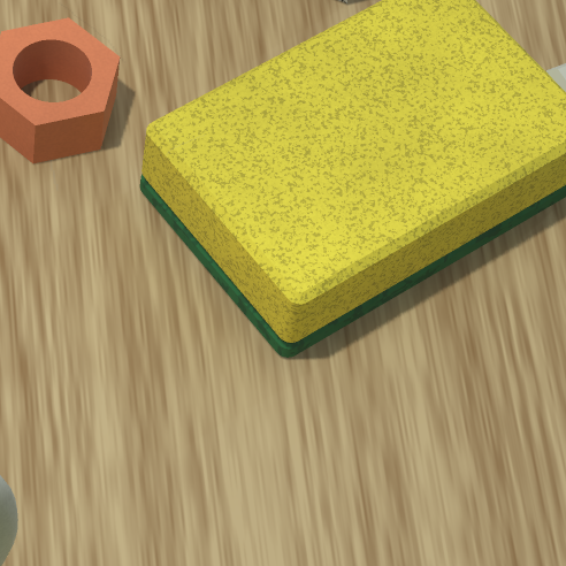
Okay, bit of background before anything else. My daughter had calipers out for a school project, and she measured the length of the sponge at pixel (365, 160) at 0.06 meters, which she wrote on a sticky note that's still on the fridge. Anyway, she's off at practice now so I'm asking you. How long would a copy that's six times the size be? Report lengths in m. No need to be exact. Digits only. 0.36
